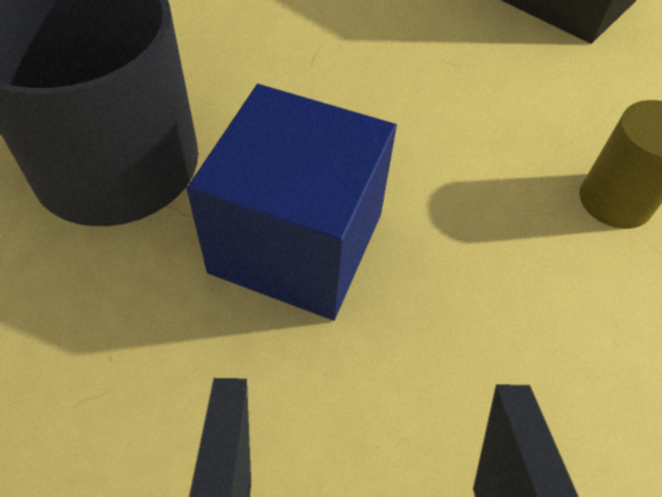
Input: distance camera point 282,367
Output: Approximately 25.2 centimetres.
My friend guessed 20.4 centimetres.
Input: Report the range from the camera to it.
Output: Close to 25.2 centimetres.
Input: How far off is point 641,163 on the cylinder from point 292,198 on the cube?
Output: It's about 14.9 centimetres.
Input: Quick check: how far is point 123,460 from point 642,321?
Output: About 21.9 centimetres.
